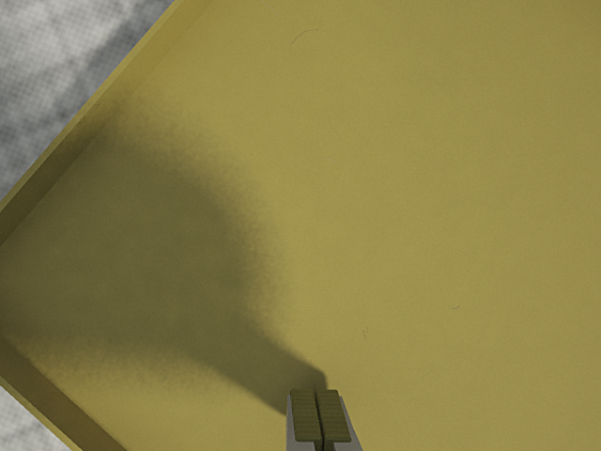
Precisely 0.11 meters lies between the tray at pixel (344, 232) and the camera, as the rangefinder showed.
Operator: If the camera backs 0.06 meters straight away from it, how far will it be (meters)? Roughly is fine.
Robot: 0.17
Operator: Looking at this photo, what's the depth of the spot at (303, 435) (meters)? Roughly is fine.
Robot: 0.09
